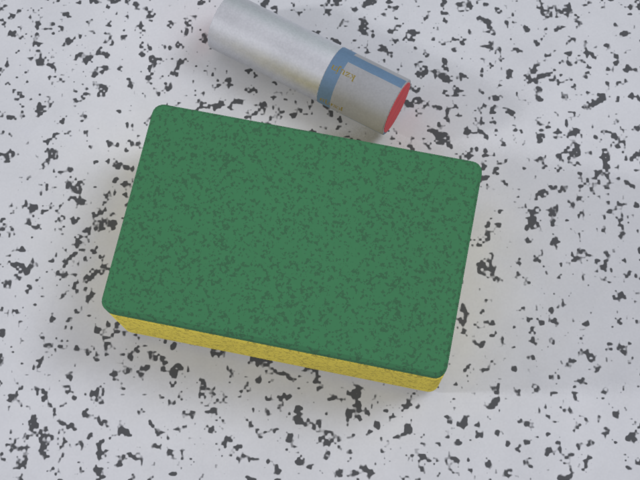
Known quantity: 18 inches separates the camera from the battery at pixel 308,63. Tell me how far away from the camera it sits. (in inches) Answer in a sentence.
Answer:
The camera is 18 inches from the battery at pixel 308,63.
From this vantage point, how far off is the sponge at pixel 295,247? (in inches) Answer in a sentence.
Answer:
That's 16.3 inches.
